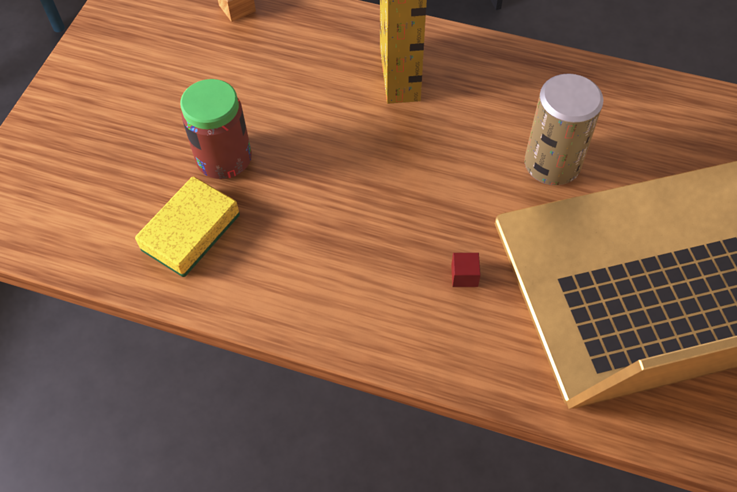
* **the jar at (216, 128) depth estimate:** 91.5 cm
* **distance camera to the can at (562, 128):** 89.1 cm
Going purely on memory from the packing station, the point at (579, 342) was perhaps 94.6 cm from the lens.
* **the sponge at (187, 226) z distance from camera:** 92.6 cm
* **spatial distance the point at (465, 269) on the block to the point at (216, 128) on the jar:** 30.6 cm
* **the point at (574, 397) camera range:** 81 cm
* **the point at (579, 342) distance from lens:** 86.7 cm
